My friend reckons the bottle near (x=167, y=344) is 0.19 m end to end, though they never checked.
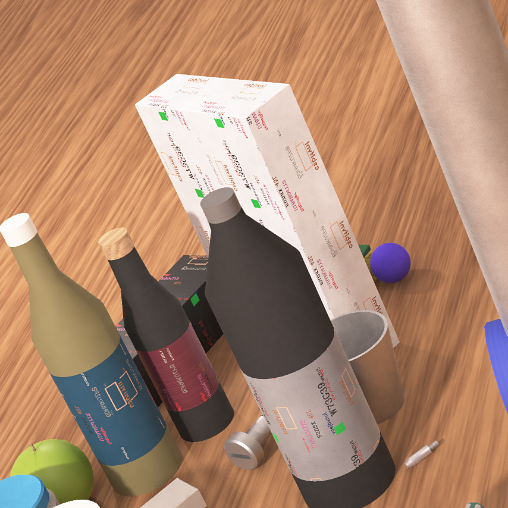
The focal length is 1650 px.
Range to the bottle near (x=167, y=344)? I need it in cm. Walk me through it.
Physical size ~ 23.6 cm
Edges: (110, 230), (212, 436)
Apparent size = sqrt((212 - 110)**2 + (436 - 230)**2) = 230 px
Distance from the camera = focal length * physical size / apparent size = 1650 * 23.6 / 230 = 169.3 cm
